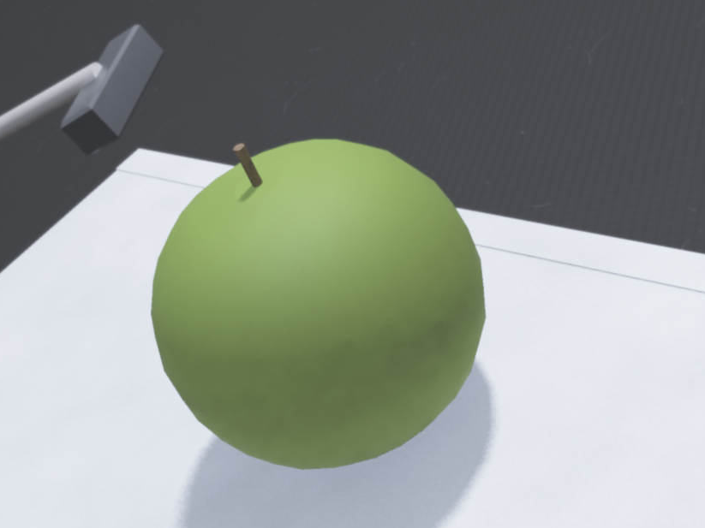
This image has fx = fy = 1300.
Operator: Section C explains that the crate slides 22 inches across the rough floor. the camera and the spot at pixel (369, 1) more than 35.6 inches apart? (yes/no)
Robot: Yes
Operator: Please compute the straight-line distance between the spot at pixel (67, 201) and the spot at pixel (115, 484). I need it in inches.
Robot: 37.7
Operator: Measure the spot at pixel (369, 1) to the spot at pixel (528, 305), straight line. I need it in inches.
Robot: 42
